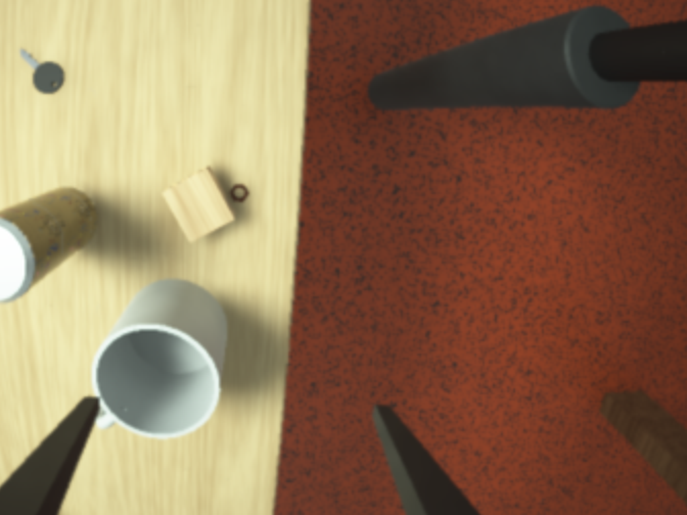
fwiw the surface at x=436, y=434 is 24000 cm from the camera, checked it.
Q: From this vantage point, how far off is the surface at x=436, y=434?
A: About 141.6 cm, going by the photo. Is 24000 cm a typo?
